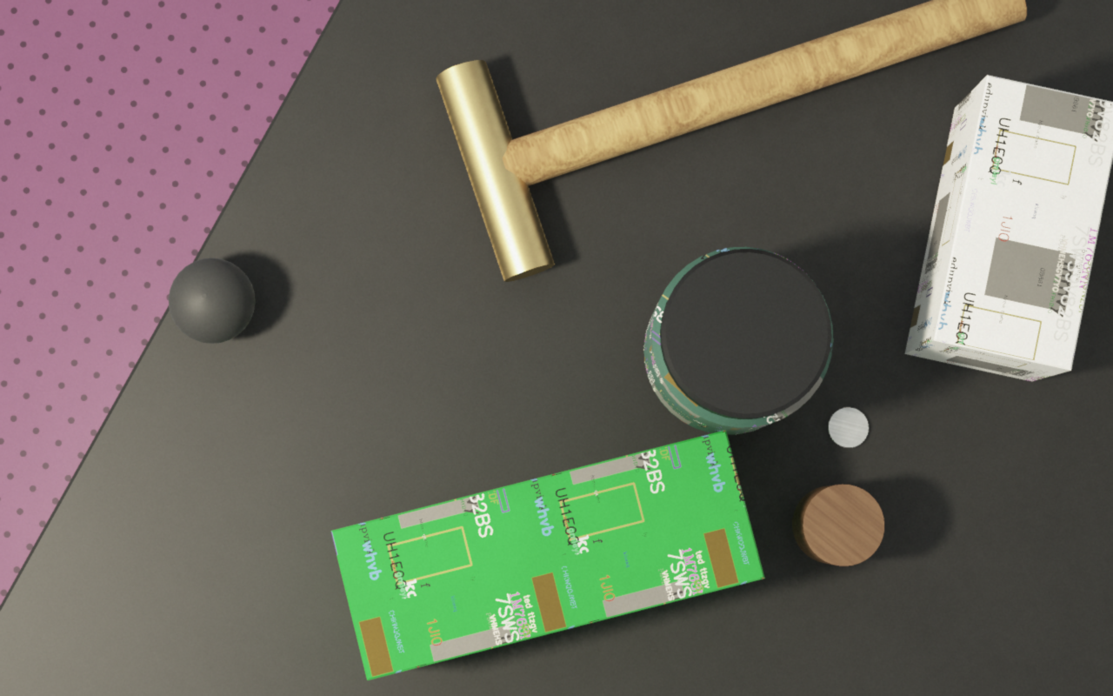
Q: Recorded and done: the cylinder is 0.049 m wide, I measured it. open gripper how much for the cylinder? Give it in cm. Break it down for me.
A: Real span = 4.9 cm (your figure)
So the width is 4.9 cm.
